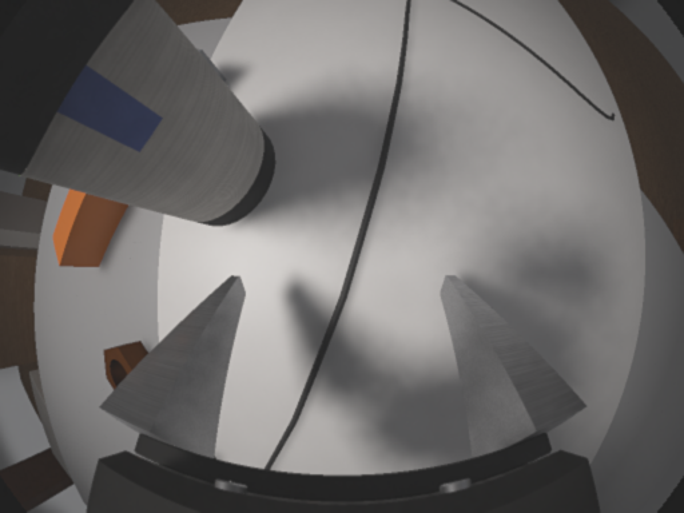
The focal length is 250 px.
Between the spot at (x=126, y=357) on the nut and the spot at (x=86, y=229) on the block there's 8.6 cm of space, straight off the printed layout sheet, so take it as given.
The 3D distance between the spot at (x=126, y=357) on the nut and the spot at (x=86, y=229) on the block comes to 8.6 cm.
